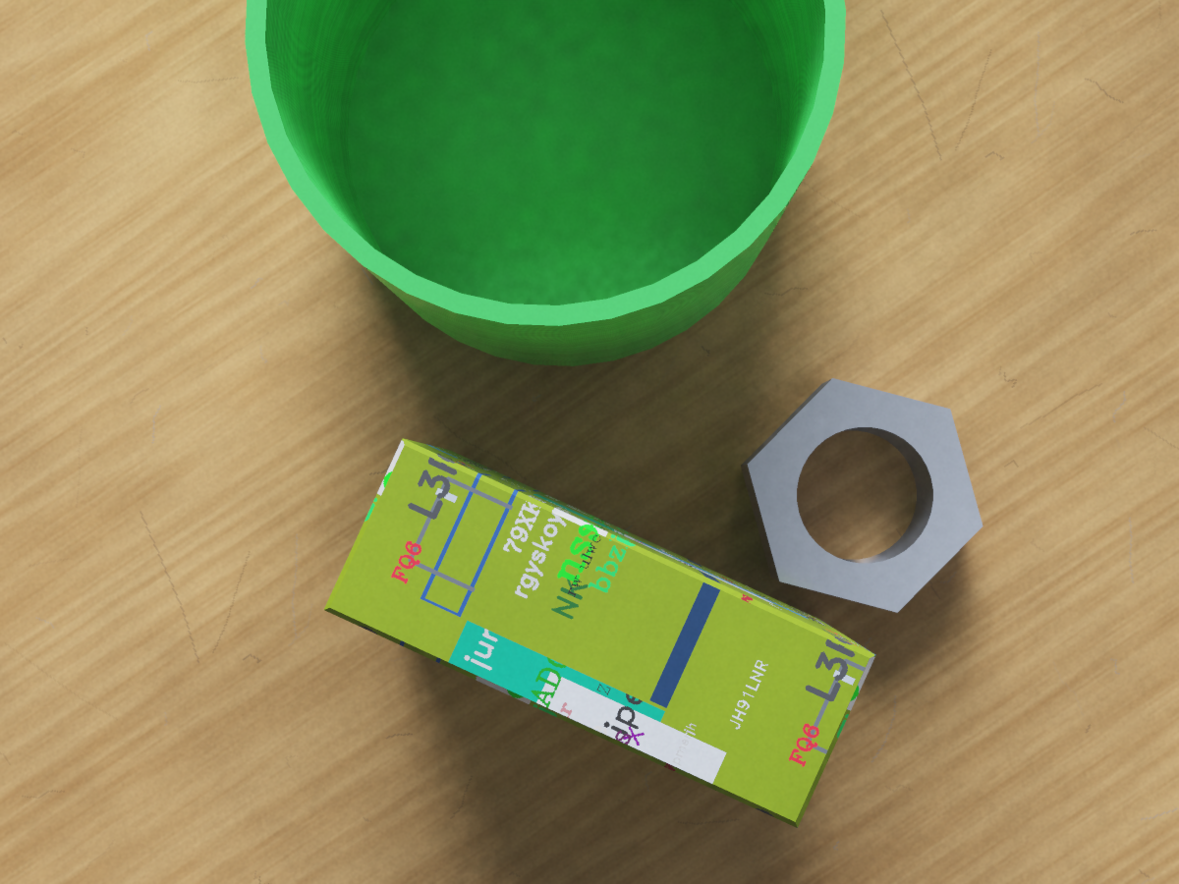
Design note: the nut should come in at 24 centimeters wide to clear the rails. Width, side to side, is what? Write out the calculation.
Depth ≈ 36.2 cm
Endpoints: (742, 463), (982, 526)
Apparent size = sqrt((982 - 742)^2 + (526 - 463)^2) = 248 px
Focal length ≈ 1980 px
True size = depth * apparent size / focal length = 36.2 * 248 / 1980 = 4.5 cm
